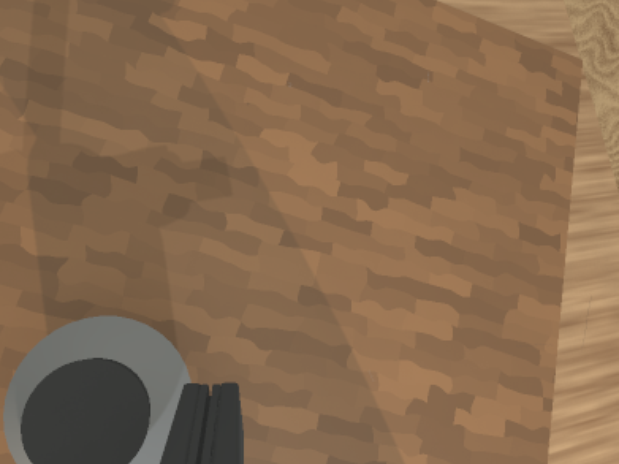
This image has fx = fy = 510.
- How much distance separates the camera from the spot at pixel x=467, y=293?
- Approximately 29.9 centimeters.
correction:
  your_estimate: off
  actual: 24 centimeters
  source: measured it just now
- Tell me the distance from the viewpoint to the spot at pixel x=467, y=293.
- 24 centimeters.
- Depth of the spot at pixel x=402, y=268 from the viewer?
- Approximately 23.3 centimeters.
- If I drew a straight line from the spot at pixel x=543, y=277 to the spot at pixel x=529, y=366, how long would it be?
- Approximately 4.4 centimeters.
